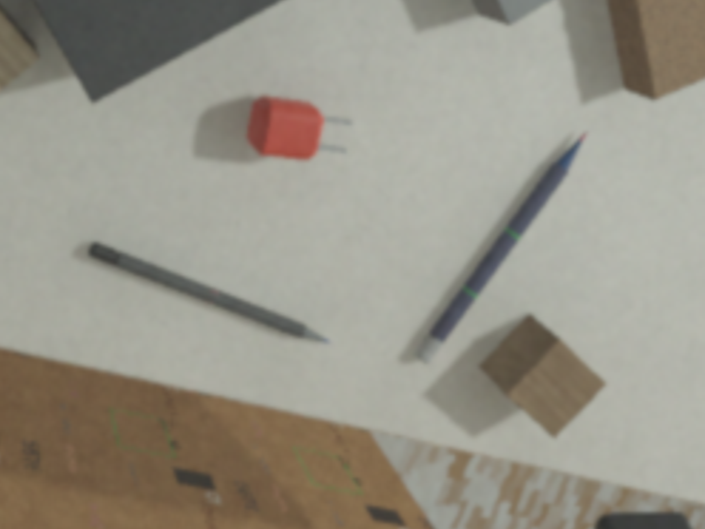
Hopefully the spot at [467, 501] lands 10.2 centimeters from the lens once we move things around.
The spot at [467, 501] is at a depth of 181.2 centimeters.
